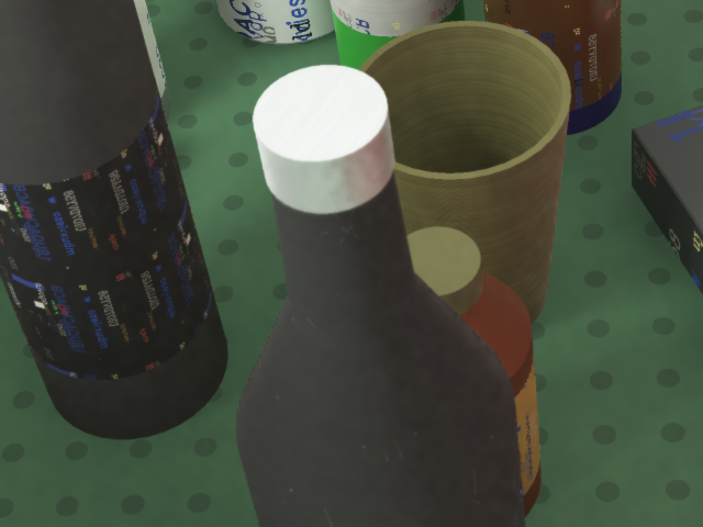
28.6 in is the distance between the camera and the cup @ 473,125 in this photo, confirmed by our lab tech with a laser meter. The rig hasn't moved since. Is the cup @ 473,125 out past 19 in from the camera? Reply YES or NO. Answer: YES
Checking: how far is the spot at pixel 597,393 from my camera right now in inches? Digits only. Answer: 28.1
